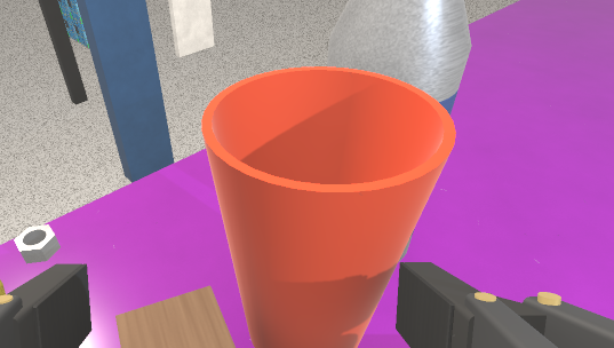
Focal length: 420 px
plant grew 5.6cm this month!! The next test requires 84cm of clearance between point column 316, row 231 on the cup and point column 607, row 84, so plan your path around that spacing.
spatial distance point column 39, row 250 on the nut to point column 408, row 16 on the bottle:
20.5cm
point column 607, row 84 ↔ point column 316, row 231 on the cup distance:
40.9cm
